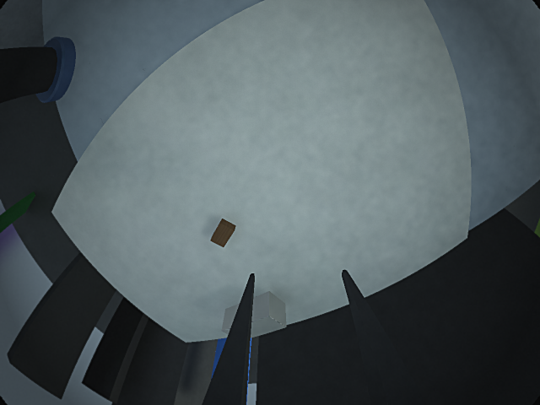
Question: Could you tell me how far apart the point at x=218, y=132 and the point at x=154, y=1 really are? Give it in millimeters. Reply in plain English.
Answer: approx 166 millimeters

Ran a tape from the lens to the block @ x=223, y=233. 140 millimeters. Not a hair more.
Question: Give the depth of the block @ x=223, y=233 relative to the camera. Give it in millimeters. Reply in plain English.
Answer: That's 140 millimeters.

